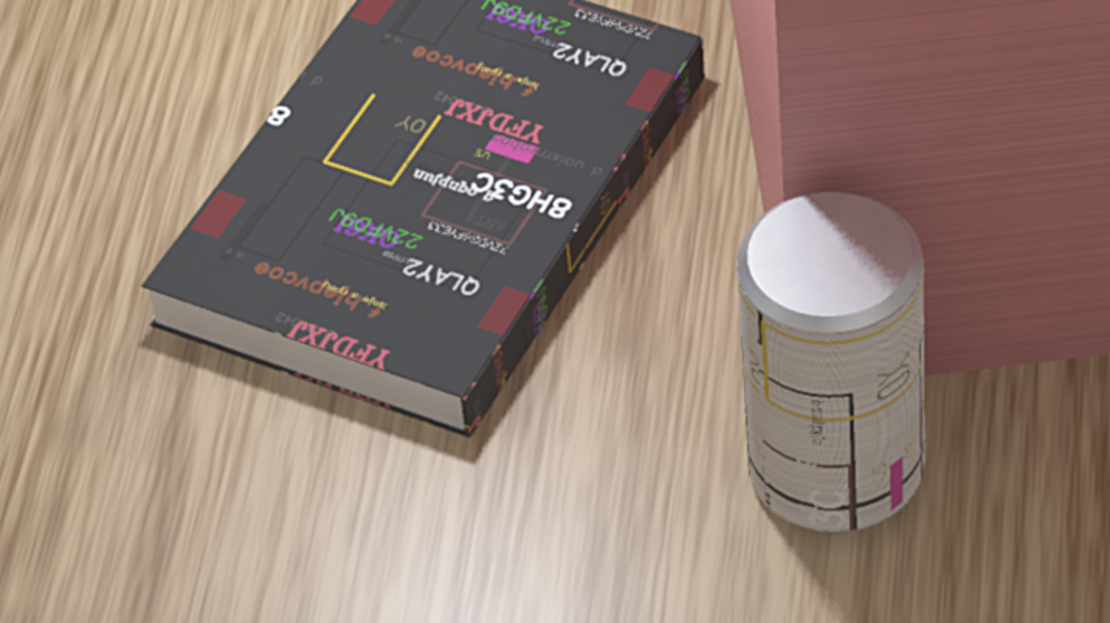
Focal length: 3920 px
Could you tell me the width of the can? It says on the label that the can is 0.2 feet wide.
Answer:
0.2 feet
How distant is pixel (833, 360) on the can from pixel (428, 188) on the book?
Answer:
0.7 feet
